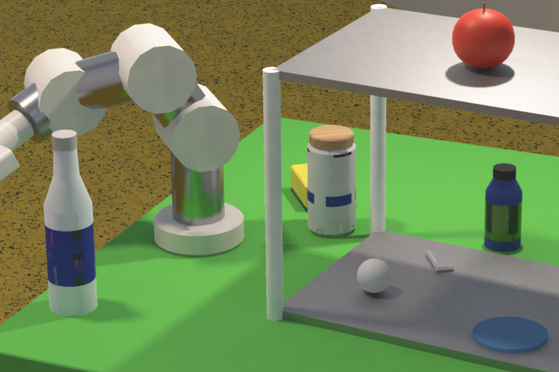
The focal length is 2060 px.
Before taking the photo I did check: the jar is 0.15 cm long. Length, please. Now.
0.15 cm can't be right. It looks like about 0.15 metres.
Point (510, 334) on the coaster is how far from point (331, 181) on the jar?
~0.39 metres
